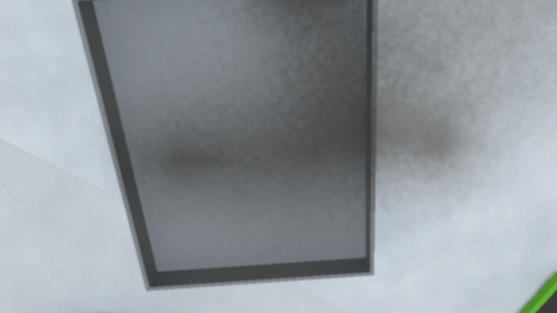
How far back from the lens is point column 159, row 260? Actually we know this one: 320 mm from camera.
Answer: 320 mm
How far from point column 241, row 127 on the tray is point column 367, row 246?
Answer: Approximately 135 mm
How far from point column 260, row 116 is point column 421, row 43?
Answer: Approximately 120 mm
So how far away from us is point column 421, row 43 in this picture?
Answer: Approximately 256 mm
